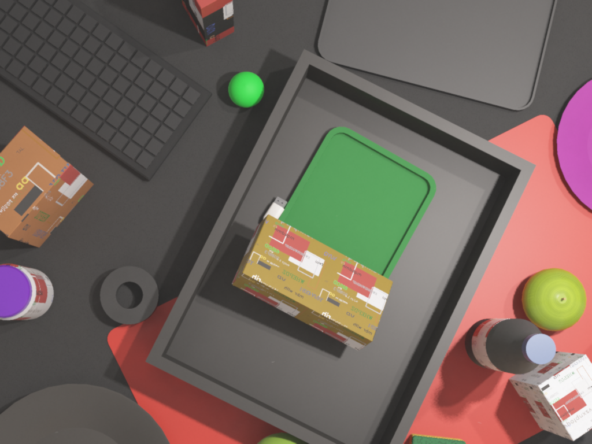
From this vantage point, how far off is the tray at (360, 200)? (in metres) 1.31 m.
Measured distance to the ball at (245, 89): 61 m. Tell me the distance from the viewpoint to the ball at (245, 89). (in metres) I think there's been a mix-up: it looks like 1.28 m, not 61 m.
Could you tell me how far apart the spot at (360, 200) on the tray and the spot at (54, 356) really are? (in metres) 0.41 m.
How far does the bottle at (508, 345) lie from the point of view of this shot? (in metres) 1.137 m.
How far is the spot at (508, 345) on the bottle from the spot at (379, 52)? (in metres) 0.408 m.
